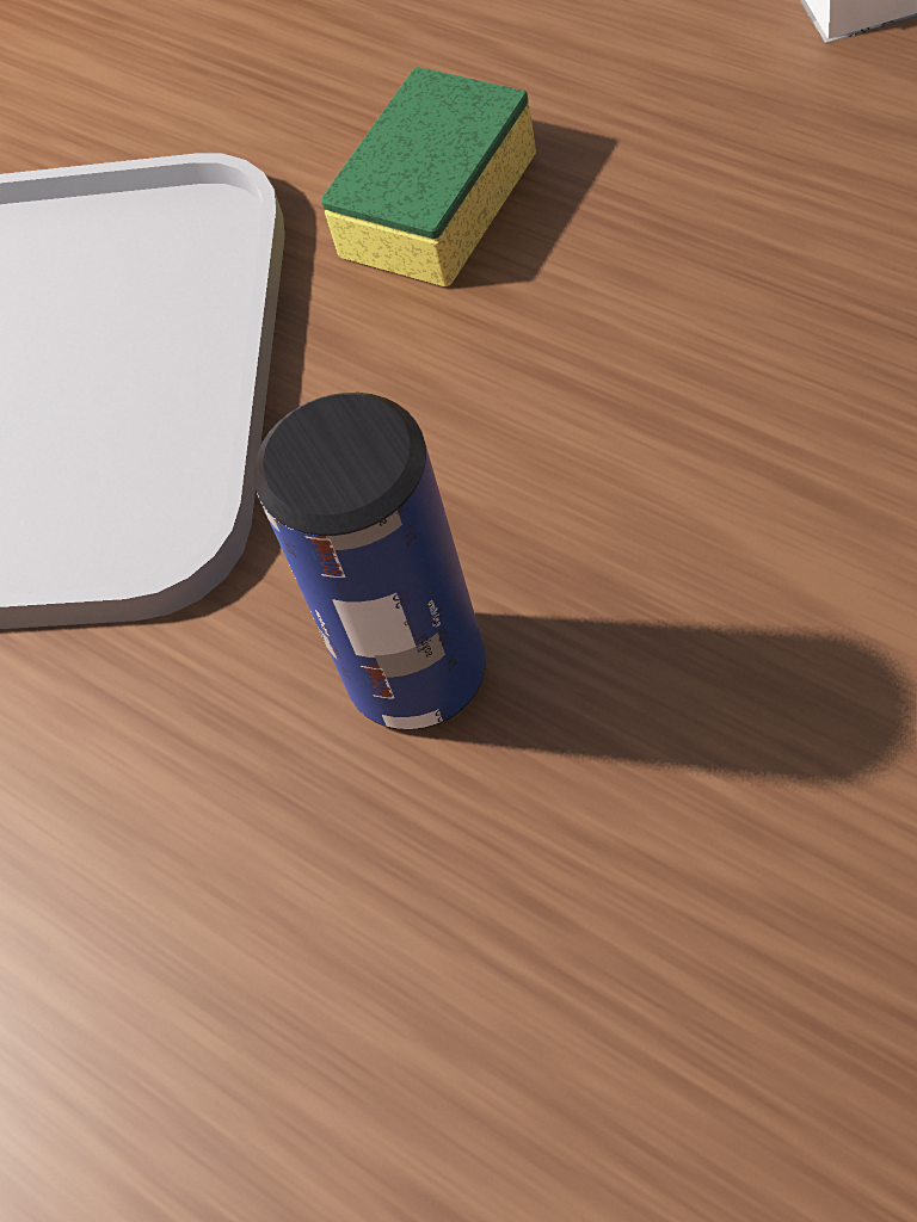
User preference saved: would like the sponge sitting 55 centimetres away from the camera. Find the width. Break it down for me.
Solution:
Distance from the camera ≈ 69.1 cm
Edges: (369, 133), (495, 214)
Apparent size = √((495 − 369)² + (214 − 133)²) = 150 px
Focal length ≈ 1580 px
Actual size = distance from the camera × apparent size ÷ focal length = 69.1 × 150 ÷ 1580 = 6.6 cm
